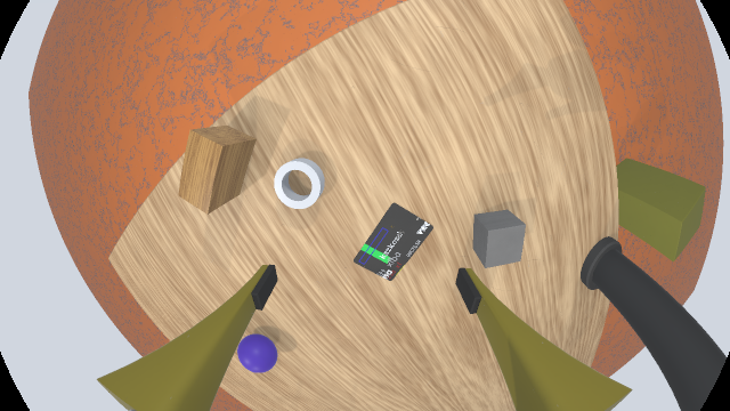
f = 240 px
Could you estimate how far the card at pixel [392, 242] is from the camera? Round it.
27 centimeters from the camera.

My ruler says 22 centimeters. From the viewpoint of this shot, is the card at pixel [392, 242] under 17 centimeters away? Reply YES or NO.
NO.

